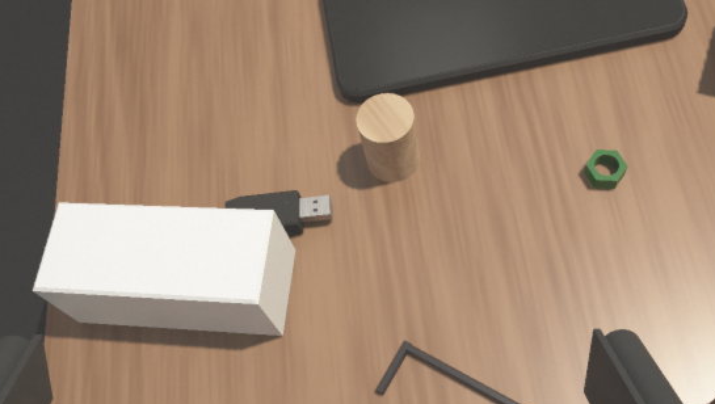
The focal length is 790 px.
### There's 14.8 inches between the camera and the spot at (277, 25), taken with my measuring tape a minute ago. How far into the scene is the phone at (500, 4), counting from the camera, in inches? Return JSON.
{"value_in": 13.8}

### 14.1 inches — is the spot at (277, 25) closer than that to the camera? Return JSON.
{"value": false}

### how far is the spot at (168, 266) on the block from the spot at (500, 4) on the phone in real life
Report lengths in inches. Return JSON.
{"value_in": 7.3}

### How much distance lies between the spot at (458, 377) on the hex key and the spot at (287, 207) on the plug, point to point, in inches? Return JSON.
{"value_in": 3.7}

